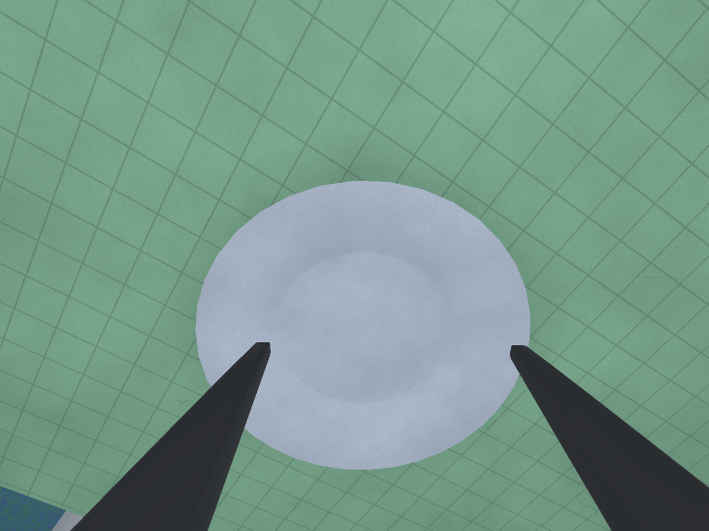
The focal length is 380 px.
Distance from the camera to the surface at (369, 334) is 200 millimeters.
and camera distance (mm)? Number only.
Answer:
200
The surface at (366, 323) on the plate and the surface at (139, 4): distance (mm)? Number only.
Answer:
170
